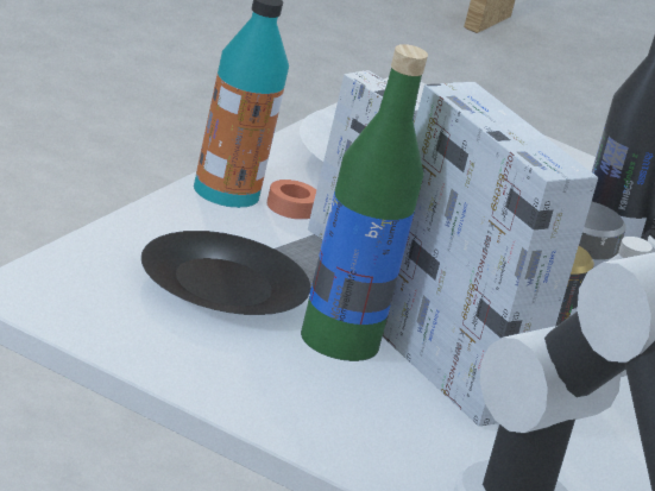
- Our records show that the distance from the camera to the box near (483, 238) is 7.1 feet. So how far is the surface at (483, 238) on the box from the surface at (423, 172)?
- 0.3 feet
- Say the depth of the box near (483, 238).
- 7.1 feet
